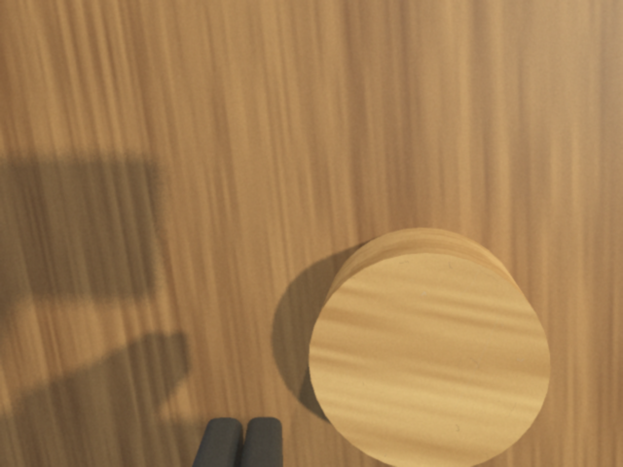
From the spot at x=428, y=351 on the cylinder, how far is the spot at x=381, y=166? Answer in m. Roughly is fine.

Roughly 0.05 meters.

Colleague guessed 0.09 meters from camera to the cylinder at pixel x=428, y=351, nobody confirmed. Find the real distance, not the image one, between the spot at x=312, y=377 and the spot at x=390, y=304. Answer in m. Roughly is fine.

My estimate is 0.03 meters.

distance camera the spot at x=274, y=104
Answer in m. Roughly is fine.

That's 0.16 meters.

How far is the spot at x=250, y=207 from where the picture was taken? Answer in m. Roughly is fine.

0.16 meters or so.

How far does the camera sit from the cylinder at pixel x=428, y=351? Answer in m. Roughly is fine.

The cylinder at pixel x=428, y=351 sits about 0.13 meters away.

